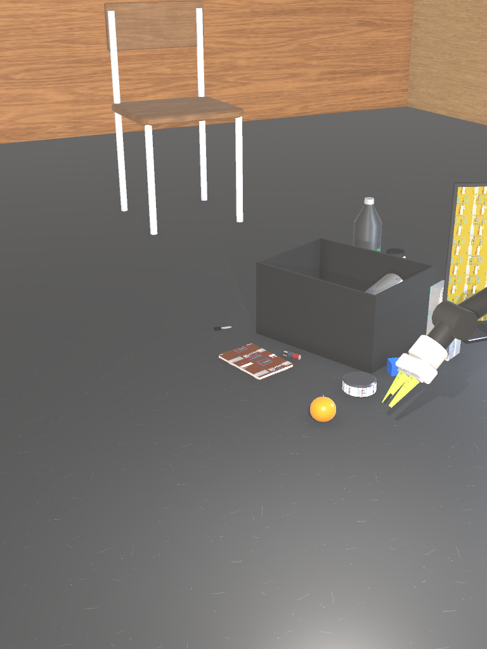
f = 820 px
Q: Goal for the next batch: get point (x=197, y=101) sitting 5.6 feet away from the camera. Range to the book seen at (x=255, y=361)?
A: 7.3 feet.
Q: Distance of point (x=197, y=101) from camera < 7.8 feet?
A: No.
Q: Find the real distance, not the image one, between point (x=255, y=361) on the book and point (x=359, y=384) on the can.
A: 1 foot.
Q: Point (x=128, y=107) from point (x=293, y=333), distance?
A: 4.9 feet.
